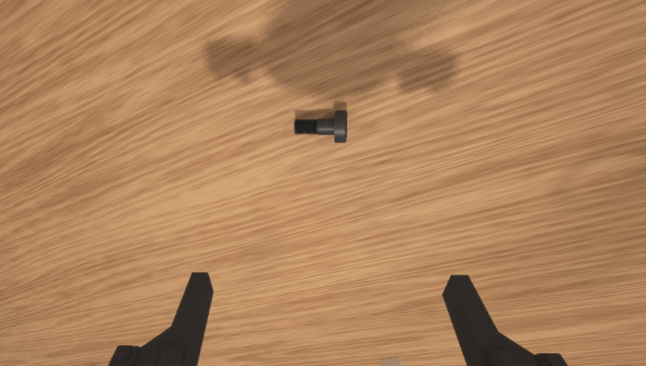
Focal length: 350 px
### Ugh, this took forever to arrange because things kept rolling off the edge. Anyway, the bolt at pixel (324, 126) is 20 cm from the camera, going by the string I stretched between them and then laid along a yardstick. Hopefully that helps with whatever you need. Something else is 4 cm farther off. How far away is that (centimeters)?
24

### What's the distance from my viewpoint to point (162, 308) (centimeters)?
34

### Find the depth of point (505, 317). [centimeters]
30

